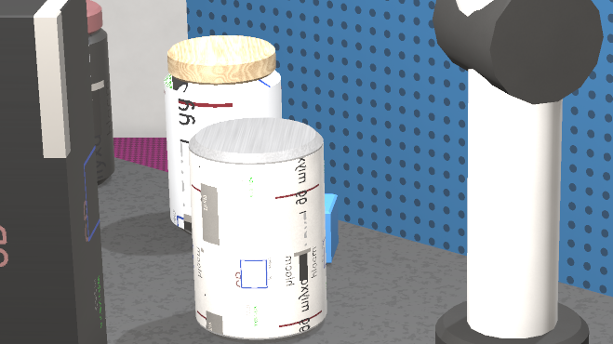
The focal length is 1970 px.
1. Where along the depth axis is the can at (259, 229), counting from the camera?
1.058 m.
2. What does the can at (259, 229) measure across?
0.073 m.
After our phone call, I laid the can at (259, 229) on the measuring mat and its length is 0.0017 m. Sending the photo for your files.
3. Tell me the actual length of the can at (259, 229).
That 0.0017 m doesn't fit this picture. I'd estimate 0.126 m.
